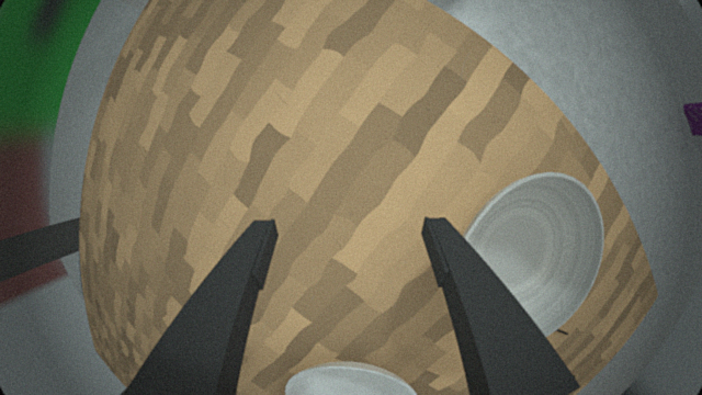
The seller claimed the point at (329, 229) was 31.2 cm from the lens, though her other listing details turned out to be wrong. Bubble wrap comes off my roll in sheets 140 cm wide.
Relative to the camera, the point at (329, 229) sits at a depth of 24.6 cm.
